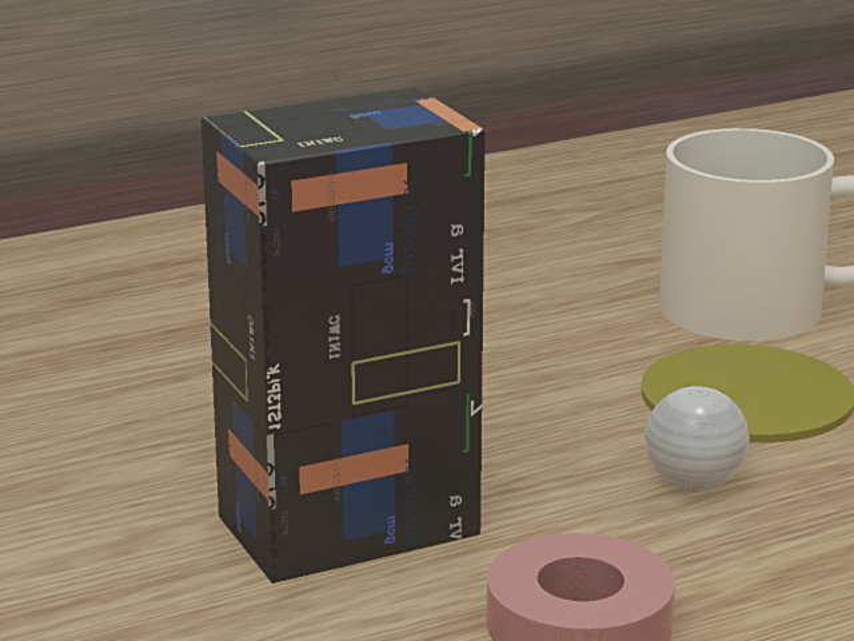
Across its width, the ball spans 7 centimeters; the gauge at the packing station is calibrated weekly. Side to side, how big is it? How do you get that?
Actual size = 7.0 cm (as stated)
Answer: 7.0 cm
